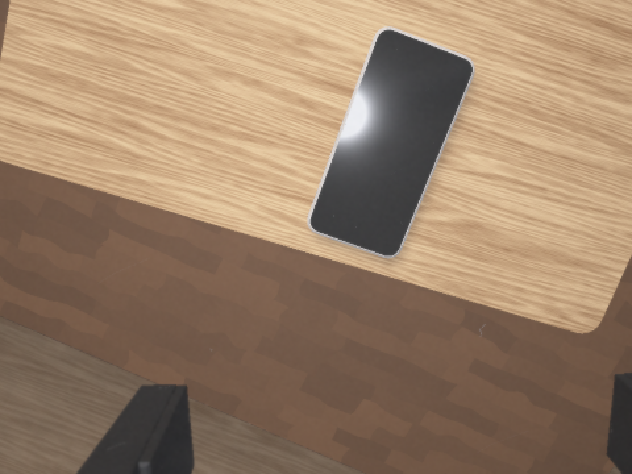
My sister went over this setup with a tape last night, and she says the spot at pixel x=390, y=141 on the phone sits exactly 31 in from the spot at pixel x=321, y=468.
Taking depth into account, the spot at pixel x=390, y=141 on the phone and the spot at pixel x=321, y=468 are 31 in apart.
